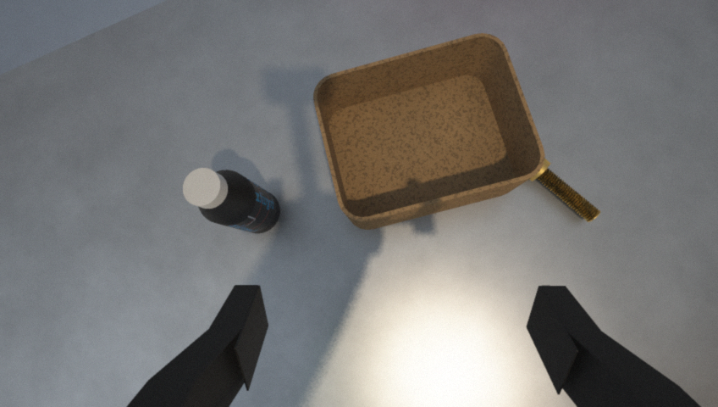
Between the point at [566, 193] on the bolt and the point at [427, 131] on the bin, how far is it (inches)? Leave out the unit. 6
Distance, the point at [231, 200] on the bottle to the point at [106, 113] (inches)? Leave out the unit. 10.6
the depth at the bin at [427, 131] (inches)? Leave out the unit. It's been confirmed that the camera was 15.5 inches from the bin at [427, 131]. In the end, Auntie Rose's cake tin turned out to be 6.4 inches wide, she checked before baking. 15.5
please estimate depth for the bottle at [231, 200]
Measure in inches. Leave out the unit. 11.6
